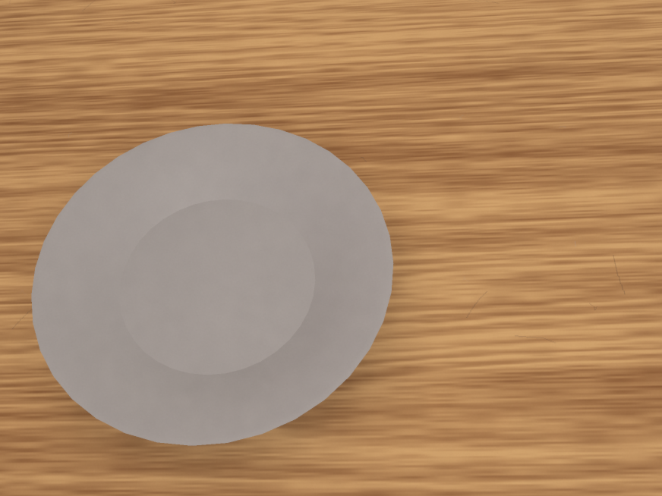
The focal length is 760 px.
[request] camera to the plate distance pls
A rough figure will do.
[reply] About 37cm
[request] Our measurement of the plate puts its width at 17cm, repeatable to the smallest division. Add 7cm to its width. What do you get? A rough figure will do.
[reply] 24cm
